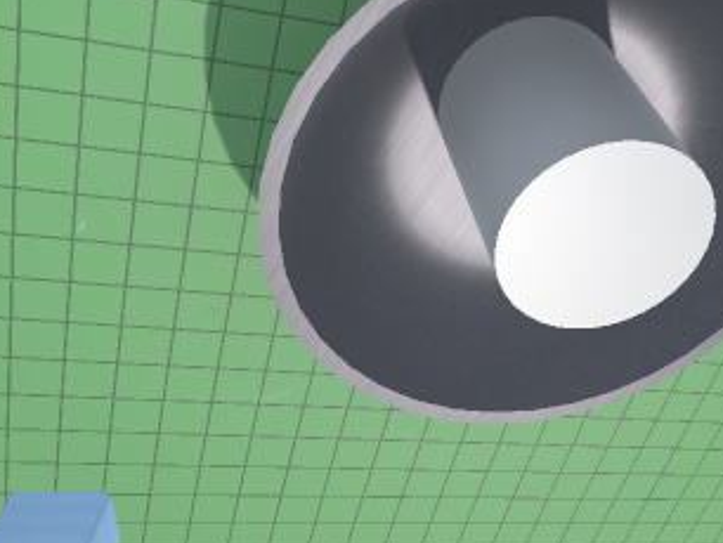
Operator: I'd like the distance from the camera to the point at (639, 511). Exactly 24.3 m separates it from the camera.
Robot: I think there's been a mix-up: it looks like 24.3 centimeters, not 24.3 m.
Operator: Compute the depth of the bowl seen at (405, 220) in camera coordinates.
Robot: 17.4 centimeters
